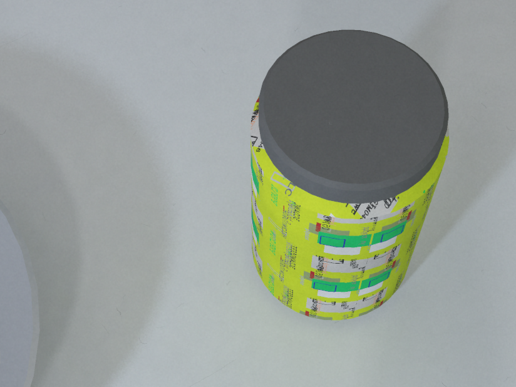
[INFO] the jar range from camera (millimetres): 369
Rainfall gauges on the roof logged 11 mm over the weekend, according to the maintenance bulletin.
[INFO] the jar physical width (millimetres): 78
